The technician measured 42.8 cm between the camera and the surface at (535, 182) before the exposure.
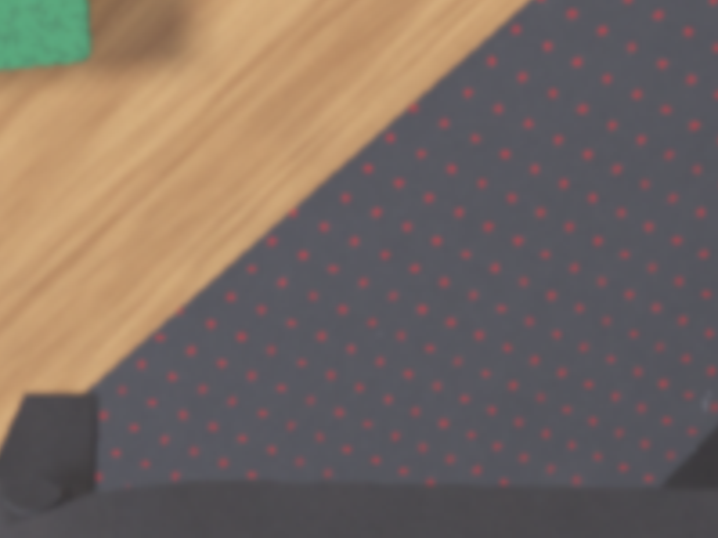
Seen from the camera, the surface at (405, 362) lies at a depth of 45.1 cm.
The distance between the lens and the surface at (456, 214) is 42.8 cm.
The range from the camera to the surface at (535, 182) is 42.8 cm.
